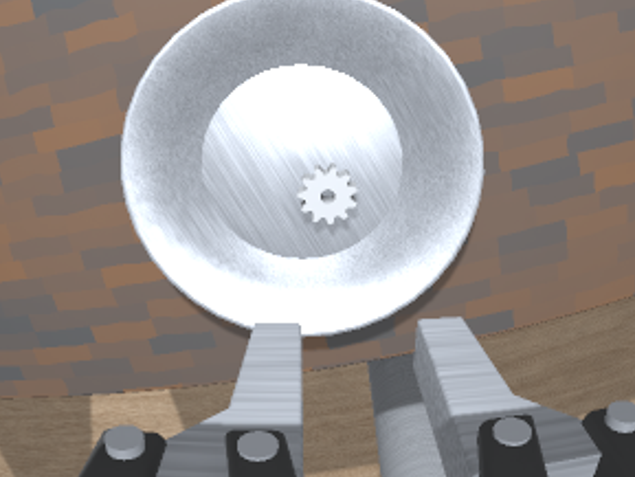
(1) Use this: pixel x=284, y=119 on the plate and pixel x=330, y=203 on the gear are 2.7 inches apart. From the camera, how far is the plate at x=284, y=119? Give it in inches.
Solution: Approx. 16.6 inches.
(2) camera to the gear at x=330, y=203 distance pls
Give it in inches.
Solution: Approx. 16.9 inches.
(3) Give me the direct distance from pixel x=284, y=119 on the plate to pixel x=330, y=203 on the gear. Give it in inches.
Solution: 2.7 inches.
